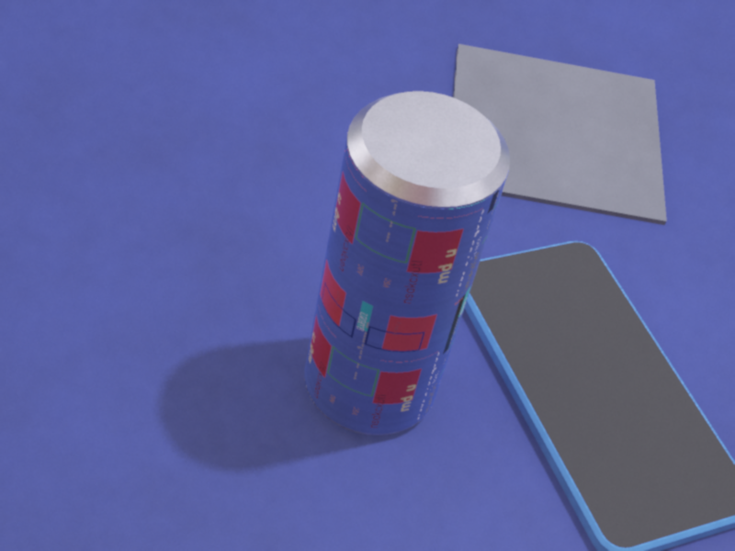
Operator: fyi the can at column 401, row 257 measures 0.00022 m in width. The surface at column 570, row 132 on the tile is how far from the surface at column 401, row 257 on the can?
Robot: I'd say 0.239 m.
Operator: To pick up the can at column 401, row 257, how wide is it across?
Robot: That 0.00022 m doesn't fit this picture. I'd estimate 0.051 m.
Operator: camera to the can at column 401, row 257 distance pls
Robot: Approximately 0.395 m.
